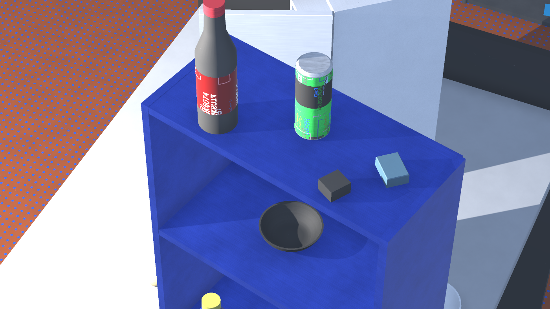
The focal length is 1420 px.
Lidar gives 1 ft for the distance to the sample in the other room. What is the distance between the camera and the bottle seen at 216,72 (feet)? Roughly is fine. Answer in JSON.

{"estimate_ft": 7}

